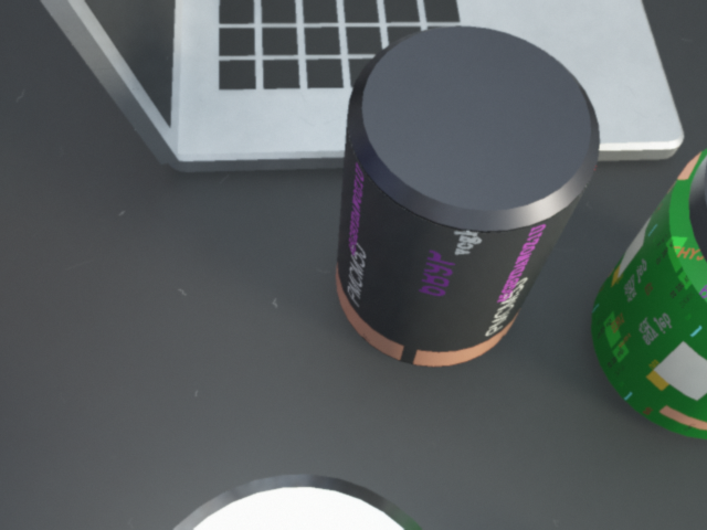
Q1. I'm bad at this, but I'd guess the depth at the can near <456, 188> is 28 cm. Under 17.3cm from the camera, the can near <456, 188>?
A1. Nope

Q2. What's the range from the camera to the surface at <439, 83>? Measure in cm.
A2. 23.8

